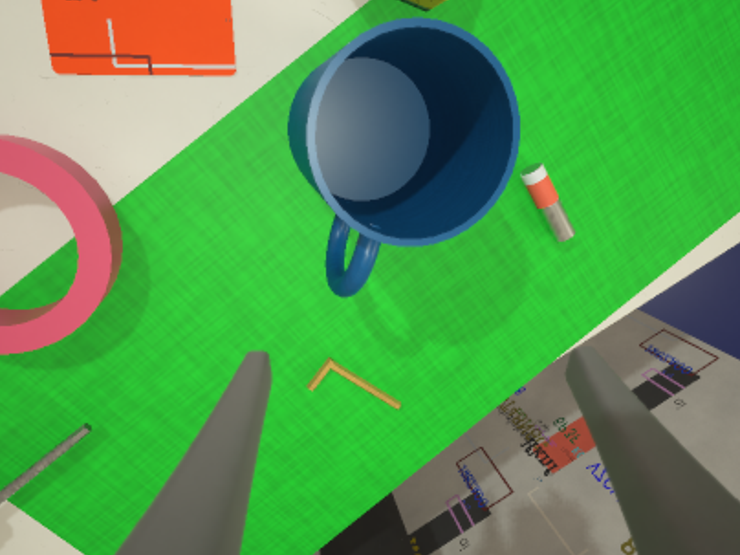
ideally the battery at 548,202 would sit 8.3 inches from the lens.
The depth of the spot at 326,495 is 14 inches.
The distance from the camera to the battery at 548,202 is 12.4 inches.
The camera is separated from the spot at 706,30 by 12.5 inches.
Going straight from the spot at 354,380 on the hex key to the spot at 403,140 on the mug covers 5.8 inches.
